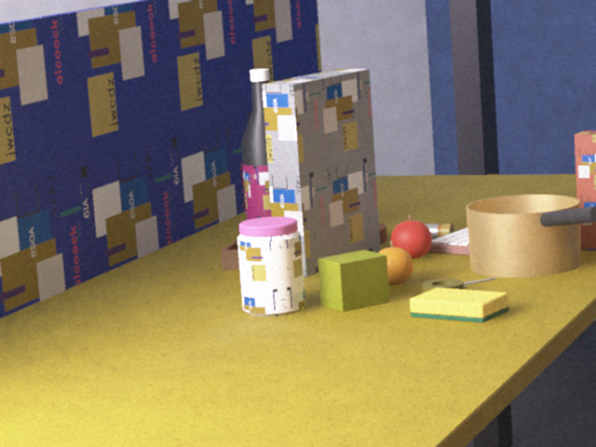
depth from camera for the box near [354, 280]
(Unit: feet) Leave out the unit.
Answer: 8.5
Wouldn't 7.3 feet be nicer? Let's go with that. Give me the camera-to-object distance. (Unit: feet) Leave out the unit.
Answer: 8.5
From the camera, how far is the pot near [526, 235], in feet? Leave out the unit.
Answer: 8.9
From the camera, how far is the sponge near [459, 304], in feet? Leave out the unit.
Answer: 8.1
